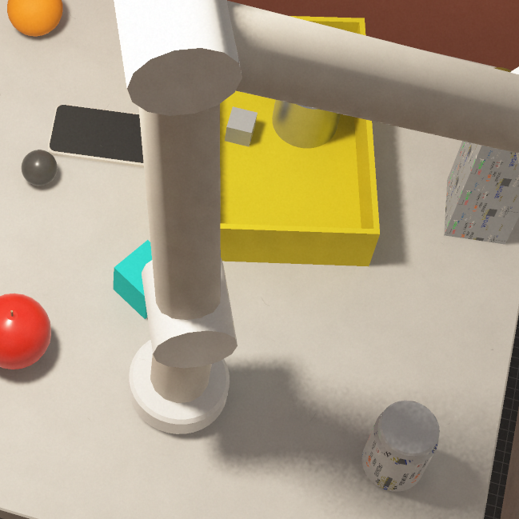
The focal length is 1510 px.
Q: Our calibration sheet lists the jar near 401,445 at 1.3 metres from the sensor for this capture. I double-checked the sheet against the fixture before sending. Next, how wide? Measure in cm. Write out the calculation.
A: Depth ~ 130.0 cm (your figure)
Edge pixels: (371, 431), (429, 460)
Apparent size = sqrt((429 - 371)**2 + (460 - 431)**2) = 65 px
Physical size = depth * apparent size / focal length = 130.0 * 65 / 1510 = 5.6 cm
